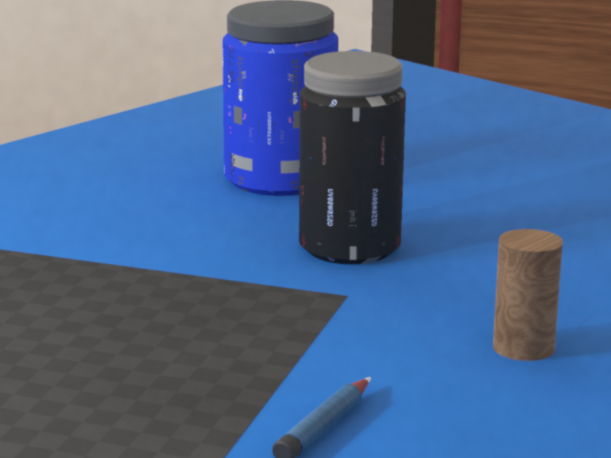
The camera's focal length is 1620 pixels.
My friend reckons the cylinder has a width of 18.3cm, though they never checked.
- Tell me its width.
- 3.4cm, roughly.
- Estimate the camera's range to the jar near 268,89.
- 116cm, roughly.
